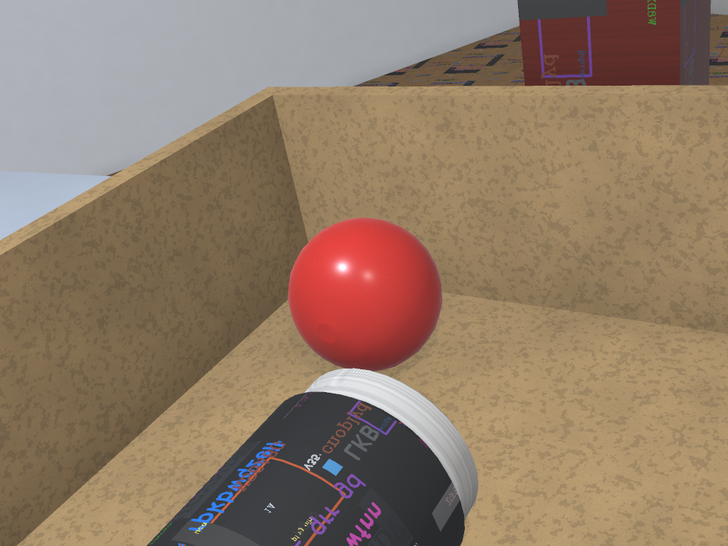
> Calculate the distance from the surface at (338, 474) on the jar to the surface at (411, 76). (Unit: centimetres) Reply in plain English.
The surface at (338, 474) on the jar and the surface at (411, 76) are 319.7 cm apart.
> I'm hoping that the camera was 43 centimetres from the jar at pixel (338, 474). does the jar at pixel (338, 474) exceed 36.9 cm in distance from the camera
No.
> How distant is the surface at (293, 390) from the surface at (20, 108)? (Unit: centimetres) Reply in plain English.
The direct distance between the surface at (20, 108) and the surface at (293, 390) works out to 262.2 cm.
